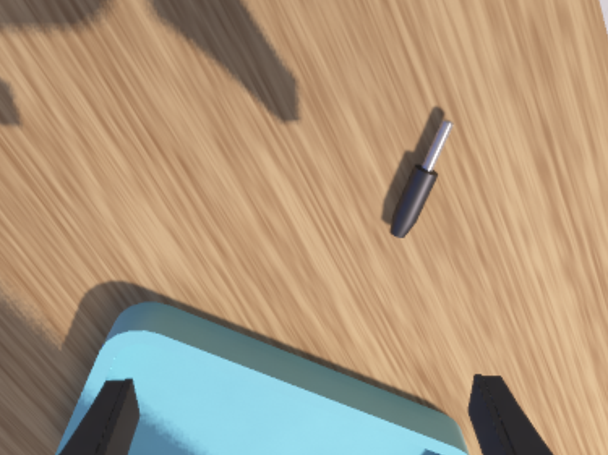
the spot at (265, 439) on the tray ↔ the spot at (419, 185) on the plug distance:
13.4 cm
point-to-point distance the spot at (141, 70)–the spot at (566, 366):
20.2 cm
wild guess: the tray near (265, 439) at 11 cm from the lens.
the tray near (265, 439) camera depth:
24.2 cm
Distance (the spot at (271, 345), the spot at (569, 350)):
12.2 cm
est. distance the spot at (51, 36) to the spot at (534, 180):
16.7 cm
